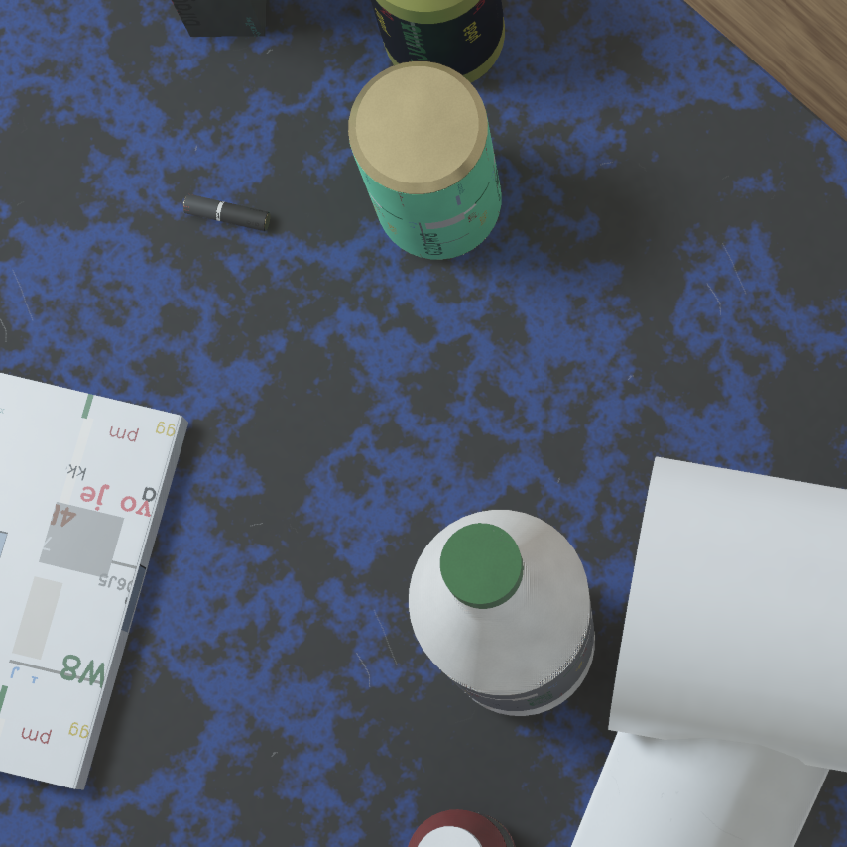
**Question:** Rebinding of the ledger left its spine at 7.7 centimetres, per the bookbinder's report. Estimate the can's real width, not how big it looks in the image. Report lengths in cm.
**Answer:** 6.3 centimetres

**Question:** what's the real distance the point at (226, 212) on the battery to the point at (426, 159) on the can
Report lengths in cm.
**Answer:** 16 centimetres

